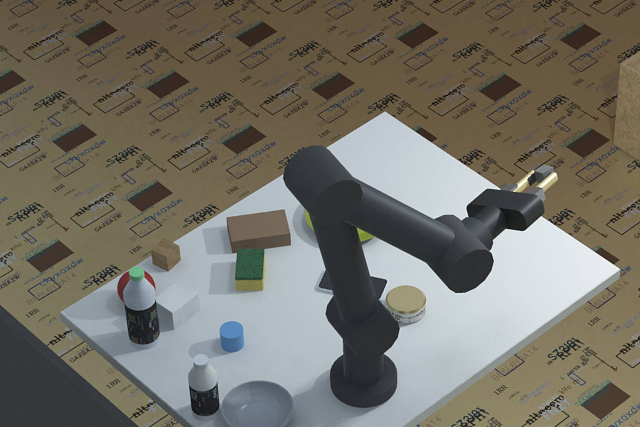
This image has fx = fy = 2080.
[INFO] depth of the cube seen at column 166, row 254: 14.6 feet
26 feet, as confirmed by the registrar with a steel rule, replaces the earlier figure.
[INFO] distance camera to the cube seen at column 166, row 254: 26 feet
